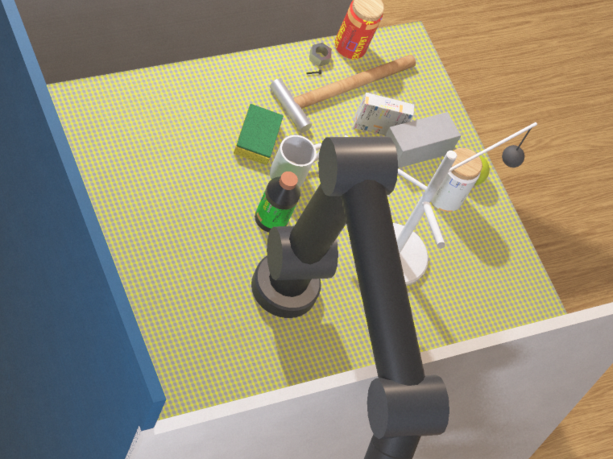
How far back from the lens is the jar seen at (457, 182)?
Looks like 318 centimeters.

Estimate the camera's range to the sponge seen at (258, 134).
About 321 centimeters.

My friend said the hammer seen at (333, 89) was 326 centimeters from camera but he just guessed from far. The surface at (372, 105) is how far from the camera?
Looks like 324 centimeters.

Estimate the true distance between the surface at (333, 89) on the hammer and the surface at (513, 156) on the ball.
approx 43 centimeters

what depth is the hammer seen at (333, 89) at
Roughly 331 centimeters.

